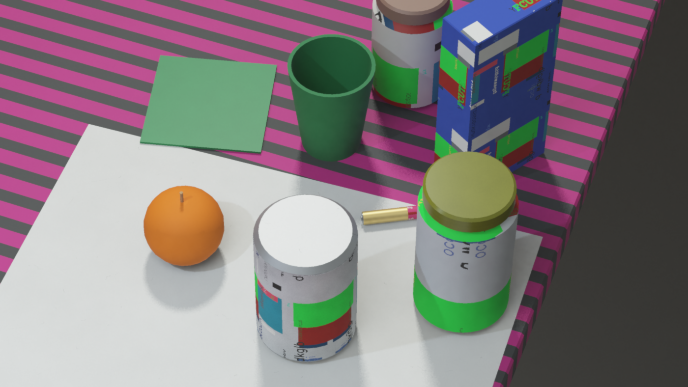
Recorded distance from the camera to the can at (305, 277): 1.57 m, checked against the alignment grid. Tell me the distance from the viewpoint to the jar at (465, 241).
1.58 m.

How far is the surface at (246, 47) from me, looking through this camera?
1.9 m.

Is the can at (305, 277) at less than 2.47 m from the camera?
Yes.

